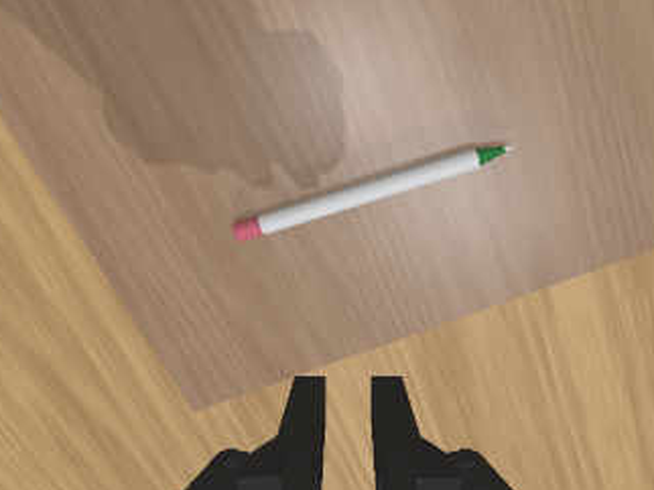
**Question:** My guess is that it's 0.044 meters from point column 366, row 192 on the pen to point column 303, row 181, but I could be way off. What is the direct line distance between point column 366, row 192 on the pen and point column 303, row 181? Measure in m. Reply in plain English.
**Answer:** Straight-line distance, point column 366, row 192 on the pen to point column 303, row 181: 0.033 meters.

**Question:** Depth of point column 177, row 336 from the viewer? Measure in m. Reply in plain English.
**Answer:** In camera coordinates, point column 177, row 336 has a depth of 0.3 meters.

